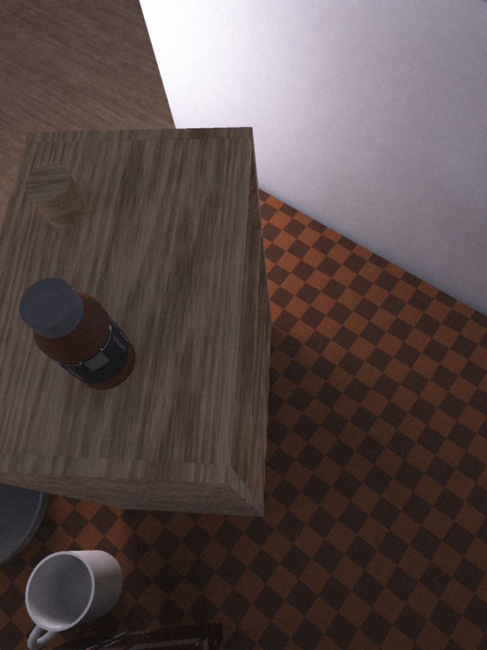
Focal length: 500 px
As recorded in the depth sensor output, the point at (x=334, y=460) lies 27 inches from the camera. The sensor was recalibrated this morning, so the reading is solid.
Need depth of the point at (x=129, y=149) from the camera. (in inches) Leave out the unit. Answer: 16.4
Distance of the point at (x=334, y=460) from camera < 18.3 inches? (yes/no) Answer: no
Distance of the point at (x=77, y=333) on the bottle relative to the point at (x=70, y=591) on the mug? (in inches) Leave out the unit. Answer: 20.6
